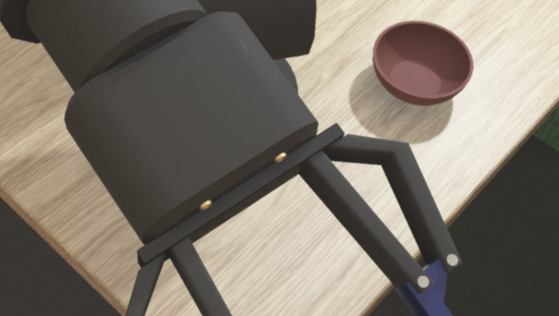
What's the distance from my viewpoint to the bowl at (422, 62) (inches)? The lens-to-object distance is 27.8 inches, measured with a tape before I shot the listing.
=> 27.8 inches
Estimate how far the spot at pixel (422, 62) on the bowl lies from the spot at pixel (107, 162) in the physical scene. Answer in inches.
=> roughly 18.7 inches
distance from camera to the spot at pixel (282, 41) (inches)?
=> roughly 20.6 inches
